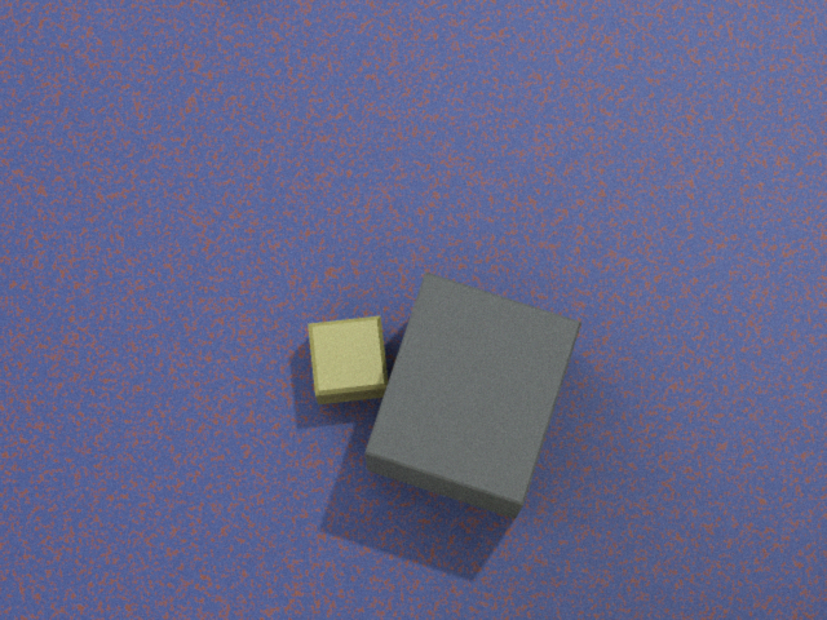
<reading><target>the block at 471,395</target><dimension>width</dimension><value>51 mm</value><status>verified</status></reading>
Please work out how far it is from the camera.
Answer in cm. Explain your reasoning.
True span ≈ 5.1 cm (from the question)
Edge pixels: (393, 369), (549, 420)
Span in pixels = √((549 - 393)² + (420 - 369)²) = 164 px
Focal length ≈ 2130 px
Depth = focal length · true span / span in pixels = 2130 · 5.1 / 164 = 66.2 cm
